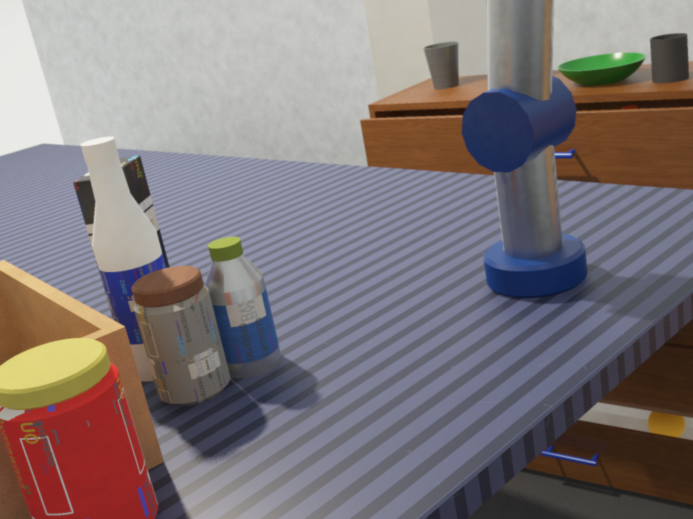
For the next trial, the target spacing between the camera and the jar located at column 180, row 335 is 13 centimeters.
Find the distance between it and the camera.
76 centimeters
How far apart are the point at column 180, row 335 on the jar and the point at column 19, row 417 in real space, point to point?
21.4 centimeters
